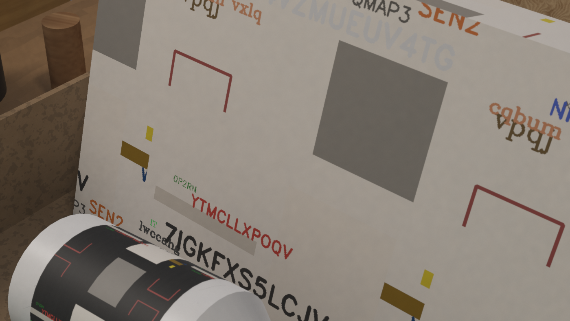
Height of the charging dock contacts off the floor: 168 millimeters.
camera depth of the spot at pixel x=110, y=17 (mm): 450
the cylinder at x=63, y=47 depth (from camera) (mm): 606
